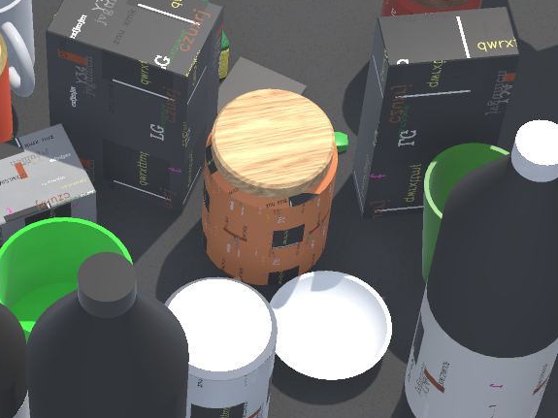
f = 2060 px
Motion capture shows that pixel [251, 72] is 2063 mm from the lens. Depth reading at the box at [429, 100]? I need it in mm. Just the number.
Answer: 1834
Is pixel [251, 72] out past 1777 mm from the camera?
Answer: yes
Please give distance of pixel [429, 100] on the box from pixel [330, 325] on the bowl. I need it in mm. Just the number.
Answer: 233
